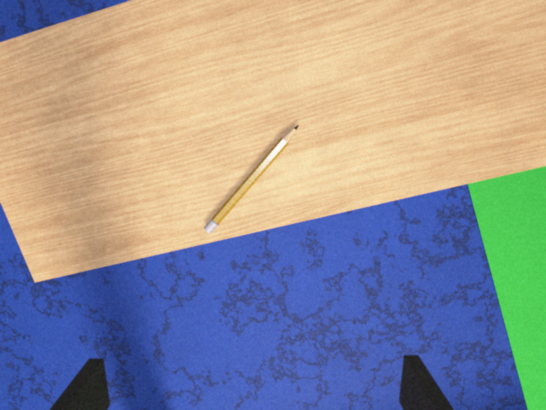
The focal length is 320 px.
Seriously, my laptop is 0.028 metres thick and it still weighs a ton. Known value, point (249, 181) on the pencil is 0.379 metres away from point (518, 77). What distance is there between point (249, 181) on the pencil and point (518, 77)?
0.379 metres
